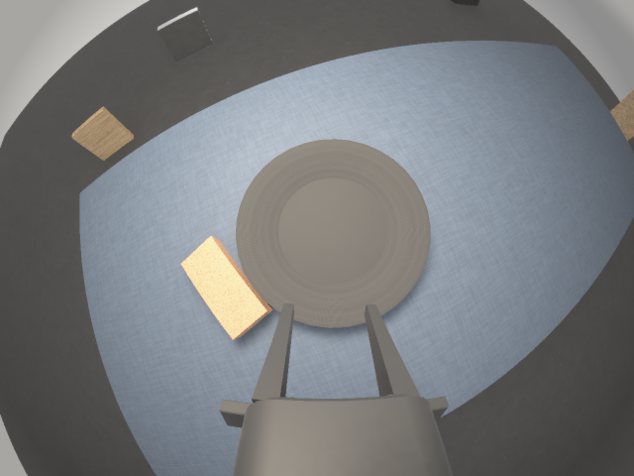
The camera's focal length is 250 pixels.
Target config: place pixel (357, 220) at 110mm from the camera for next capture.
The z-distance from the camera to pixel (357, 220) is 343mm.
